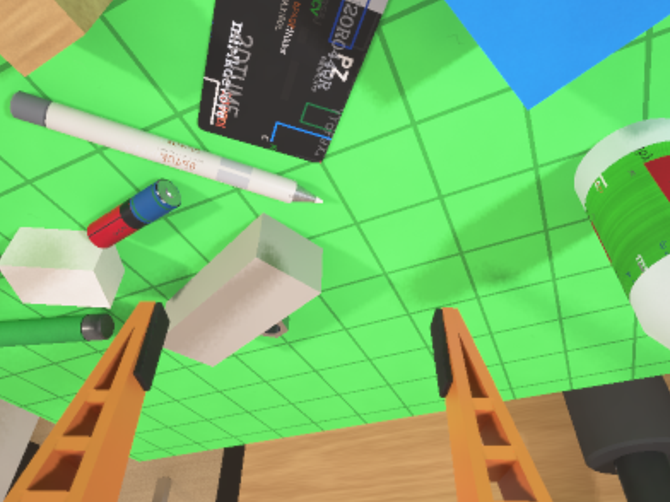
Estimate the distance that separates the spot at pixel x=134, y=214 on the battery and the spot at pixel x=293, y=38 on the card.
4.2 inches

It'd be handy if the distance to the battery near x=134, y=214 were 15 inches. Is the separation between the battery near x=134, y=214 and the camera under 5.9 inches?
No

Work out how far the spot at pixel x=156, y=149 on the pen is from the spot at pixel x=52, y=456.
5 inches

